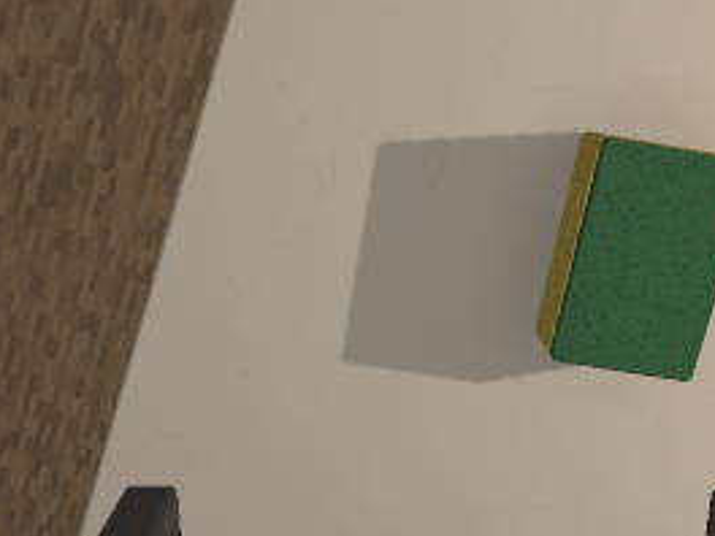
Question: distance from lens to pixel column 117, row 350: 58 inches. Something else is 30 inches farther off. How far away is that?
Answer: That would be 88 inches.

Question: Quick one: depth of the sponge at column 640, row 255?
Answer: The camera sees the sponge at column 640, row 255 at a depth of 18.1 inches.

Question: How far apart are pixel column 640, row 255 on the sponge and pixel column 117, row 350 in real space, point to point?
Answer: Taking depth into account, pixel column 640, row 255 on the sponge and pixel column 117, row 350 are 47.3 inches apart.

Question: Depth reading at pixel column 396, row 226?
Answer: Pixel column 396, row 226 has a depth from the camera of 20 inches.

